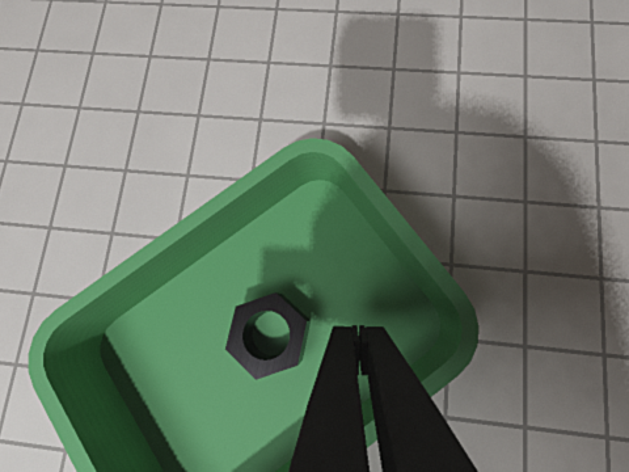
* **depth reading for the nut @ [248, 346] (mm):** 166
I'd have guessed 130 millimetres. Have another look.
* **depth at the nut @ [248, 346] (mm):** 166
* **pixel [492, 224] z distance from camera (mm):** 181
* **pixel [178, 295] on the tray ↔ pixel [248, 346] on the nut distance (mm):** 46
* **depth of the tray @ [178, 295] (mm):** 186
